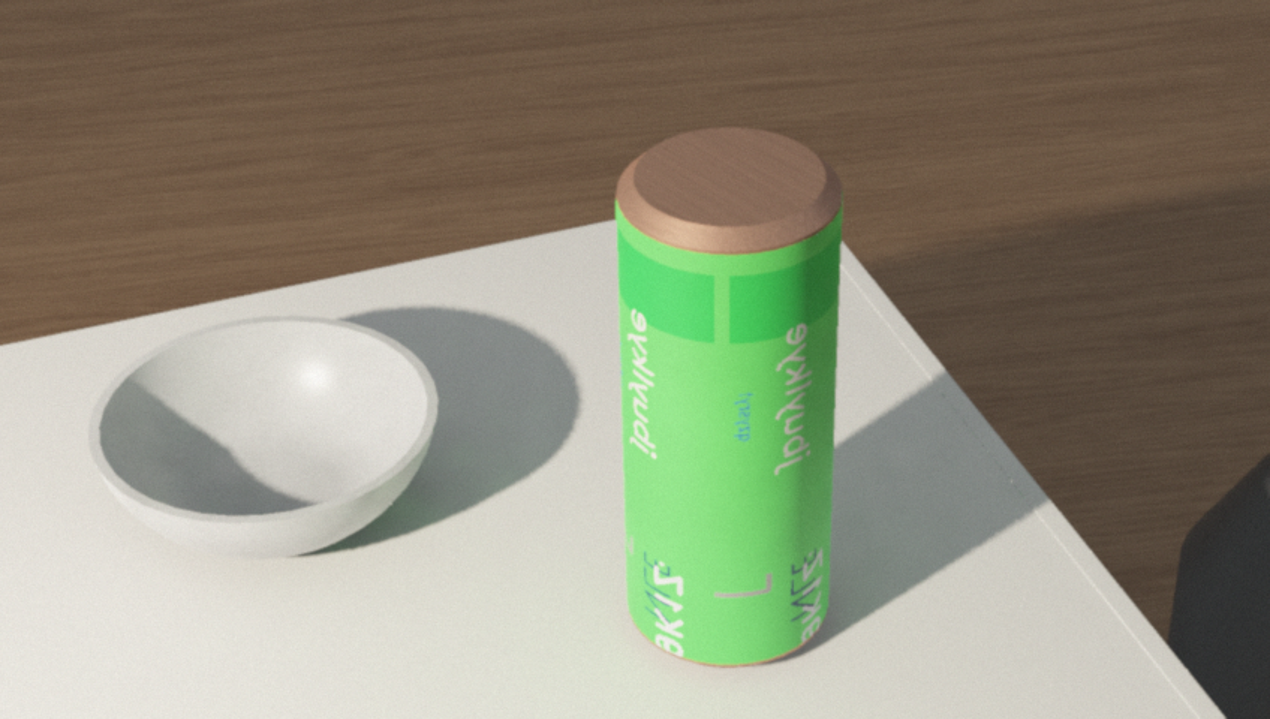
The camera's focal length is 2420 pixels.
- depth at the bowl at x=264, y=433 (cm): 70
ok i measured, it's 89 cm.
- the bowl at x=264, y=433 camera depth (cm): 89
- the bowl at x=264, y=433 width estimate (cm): 12
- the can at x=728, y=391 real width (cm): 7
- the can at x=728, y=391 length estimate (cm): 18
